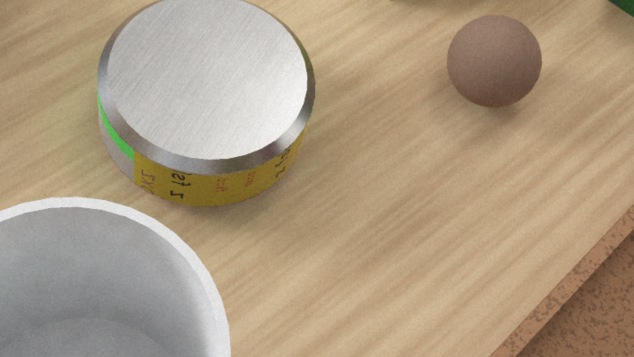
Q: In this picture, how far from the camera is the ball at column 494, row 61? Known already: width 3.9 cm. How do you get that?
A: Actual size = 3.9 cm (given)
Edge pixels: (447, 60), (541, 60)
Size in the image = 541 - 447 = 94 px
Focal length ≈ 920 px
Depth = focal length * actual size / size in the image = 920 * 3.9 / 94 = 38.2 cm
